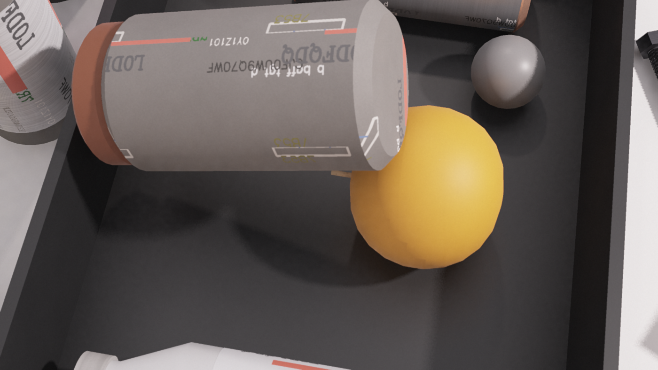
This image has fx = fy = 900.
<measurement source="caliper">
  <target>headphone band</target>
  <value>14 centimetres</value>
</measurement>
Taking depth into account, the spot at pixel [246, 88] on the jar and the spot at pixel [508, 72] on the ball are 17 centimetres apart.
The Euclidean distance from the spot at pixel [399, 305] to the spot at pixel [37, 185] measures 21 centimetres.
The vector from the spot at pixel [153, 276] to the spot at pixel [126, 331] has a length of 3 centimetres.
